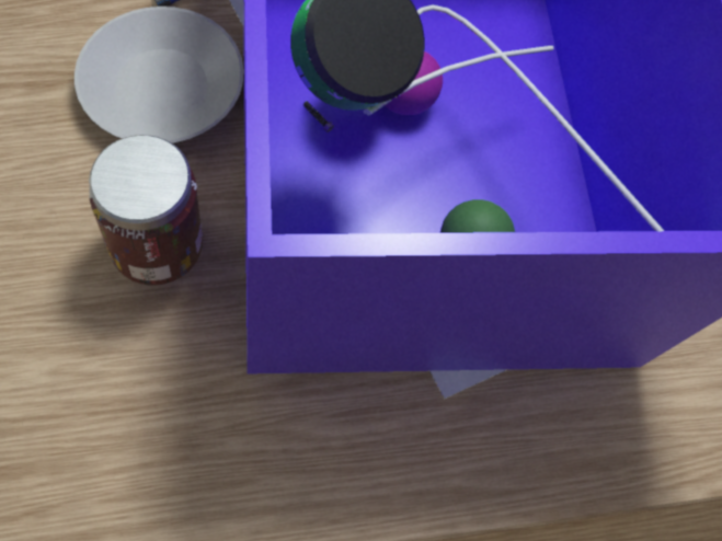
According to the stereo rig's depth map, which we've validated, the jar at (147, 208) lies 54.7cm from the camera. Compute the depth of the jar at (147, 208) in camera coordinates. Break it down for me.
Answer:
Distance = 54.7 cm (as stated)
There's nothing to calculate: the depth is 54.7 cm.
